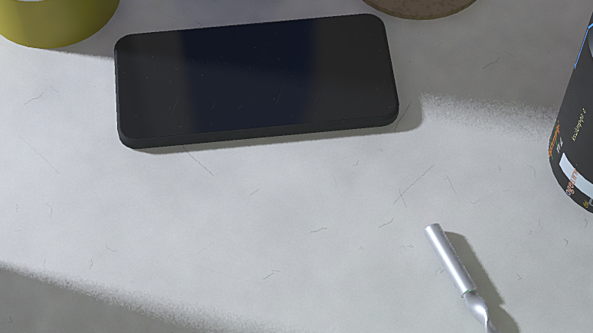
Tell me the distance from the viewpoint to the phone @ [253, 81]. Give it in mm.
620 mm
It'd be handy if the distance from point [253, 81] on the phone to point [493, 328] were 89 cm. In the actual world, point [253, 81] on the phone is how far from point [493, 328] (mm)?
178 mm
